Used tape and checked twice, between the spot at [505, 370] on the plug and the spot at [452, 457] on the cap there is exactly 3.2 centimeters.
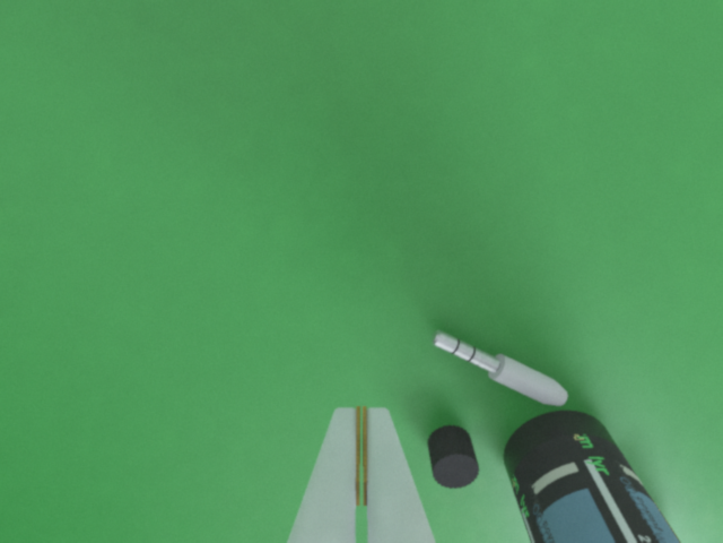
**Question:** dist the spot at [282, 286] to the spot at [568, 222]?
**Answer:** 8 centimeters.

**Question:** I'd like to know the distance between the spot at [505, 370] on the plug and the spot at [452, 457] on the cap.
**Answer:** 3.2 centimeters.

